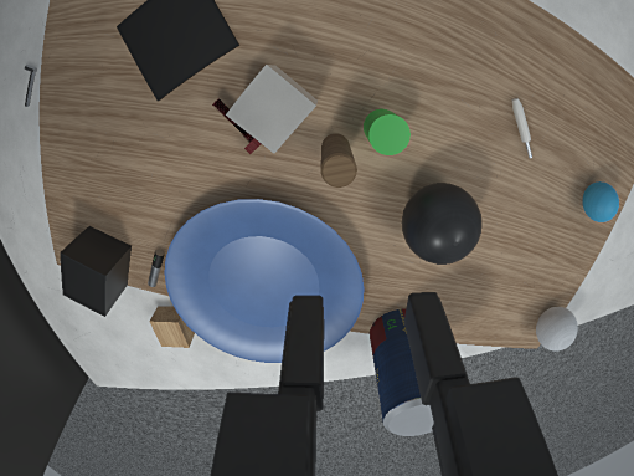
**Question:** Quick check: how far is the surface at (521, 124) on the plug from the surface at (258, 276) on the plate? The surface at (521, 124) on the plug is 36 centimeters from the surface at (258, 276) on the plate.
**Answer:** Between the surface at (521, 124) on the plug and the surface at (258, 276) on the plate, the distance is 36 centimeters.

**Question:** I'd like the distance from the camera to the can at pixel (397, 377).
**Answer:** The can at pixel (397, 377) sits 33.8 centimeters from the camera.

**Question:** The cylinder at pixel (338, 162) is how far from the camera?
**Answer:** In camera coordinates, the cylinder at pixel (338, 162) has a depth of 25.4 centimeters.

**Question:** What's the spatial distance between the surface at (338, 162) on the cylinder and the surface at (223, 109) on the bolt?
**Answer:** The direct distance between the surface at (338, 162) on the cylinder and the surface at (223, 109) on the bolt works out to 13.7 centimeters.

